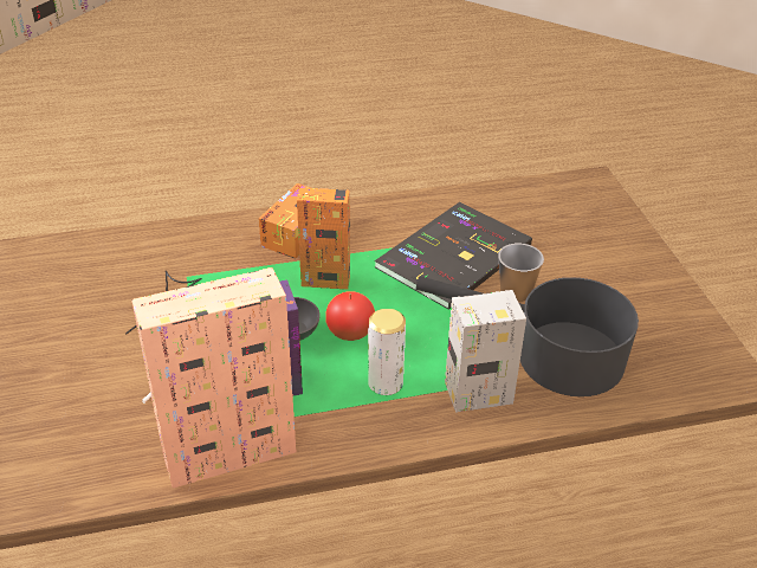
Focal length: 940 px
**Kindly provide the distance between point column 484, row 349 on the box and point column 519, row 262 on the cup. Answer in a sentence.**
It comes to 0.32 metres.

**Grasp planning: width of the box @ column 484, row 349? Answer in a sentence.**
It measures about 0.1 metres.

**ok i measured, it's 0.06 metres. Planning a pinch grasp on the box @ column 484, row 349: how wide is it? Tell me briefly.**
0.06 metres wide.

